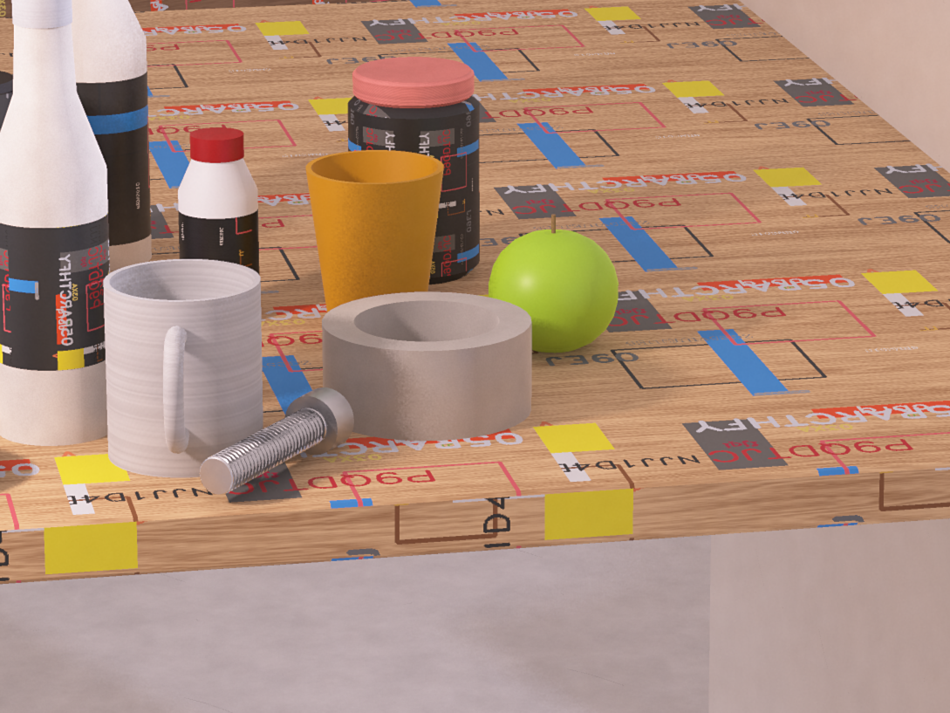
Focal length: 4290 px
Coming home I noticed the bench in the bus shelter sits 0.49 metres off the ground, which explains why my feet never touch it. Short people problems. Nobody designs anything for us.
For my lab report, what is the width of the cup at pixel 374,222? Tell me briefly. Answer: Maybe 0.07 metres.
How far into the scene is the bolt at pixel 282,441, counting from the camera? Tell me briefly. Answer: Estimated at 2.13 metres.
